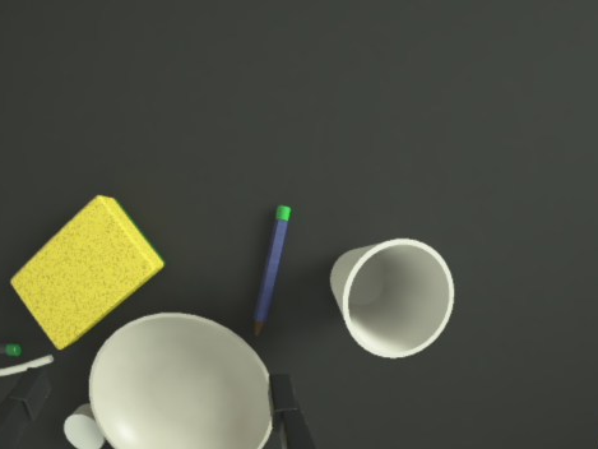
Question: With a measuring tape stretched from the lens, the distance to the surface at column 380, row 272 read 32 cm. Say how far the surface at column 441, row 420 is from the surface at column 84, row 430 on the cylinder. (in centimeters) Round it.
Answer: Straight line: 32 cm.

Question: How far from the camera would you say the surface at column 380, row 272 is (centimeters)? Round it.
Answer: According to the information above, 32 cm.

